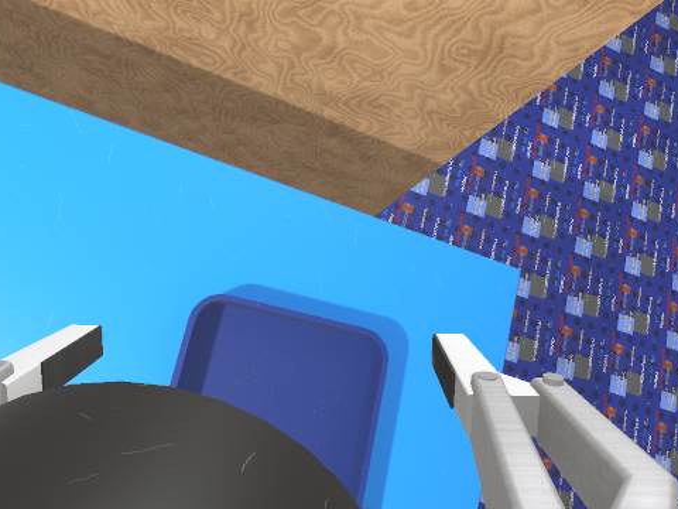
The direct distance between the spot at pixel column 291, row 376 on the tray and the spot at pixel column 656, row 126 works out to 1651 mm.
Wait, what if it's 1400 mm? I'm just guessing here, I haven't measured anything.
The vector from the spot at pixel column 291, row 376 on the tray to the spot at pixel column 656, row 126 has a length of 1651 mm.
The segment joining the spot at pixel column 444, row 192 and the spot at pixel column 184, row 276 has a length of 1031 mm.
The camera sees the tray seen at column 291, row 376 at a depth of 488 mm.
